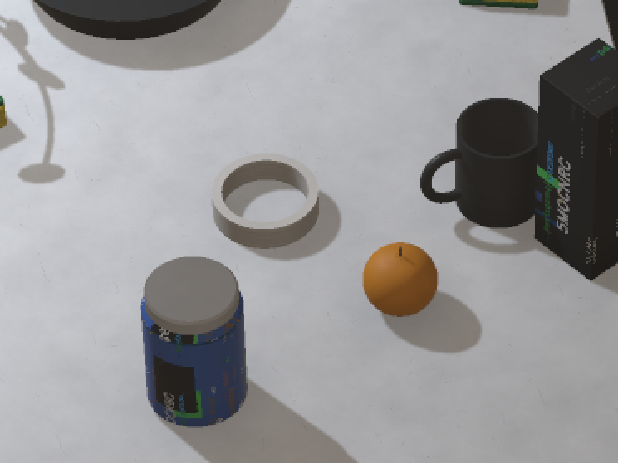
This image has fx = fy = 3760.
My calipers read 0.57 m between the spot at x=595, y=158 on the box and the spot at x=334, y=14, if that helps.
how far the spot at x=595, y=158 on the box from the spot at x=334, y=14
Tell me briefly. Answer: From what you told me, 0.57 m.
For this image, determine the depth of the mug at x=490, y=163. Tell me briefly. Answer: 4.23 m from the camera.
